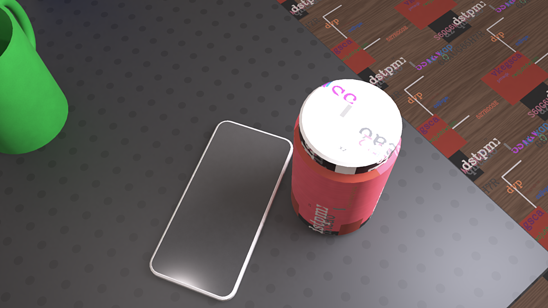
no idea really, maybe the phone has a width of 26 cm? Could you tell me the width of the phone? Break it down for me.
Distance ~ 45.4 cm
Opposite edges: (184, 192), (263, 224)
Apparent size = sqrt((263 - 184)**2 + (224 - 192)**2) = 85 px
Focal length ~ 520 px
True size = distance * apparent size / focal length = 45.4 * 85 / 520 = 7.4 cm
